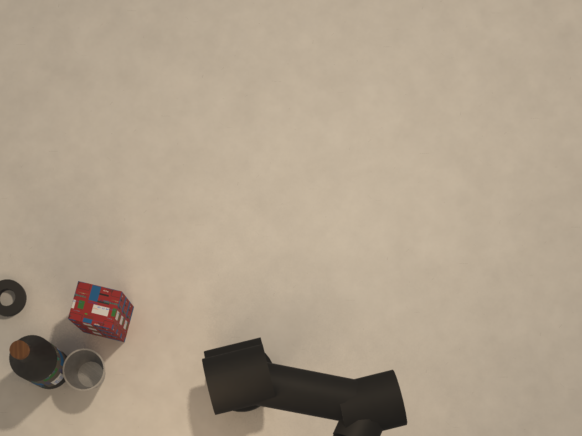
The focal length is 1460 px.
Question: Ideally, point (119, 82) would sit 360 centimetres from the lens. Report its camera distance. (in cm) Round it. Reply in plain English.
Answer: Approximately 277 centimetres.

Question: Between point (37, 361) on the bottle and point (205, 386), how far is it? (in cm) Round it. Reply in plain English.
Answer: About 35 centimetres.

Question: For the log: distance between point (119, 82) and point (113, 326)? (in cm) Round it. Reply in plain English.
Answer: Somewhere around 52 centimetres.

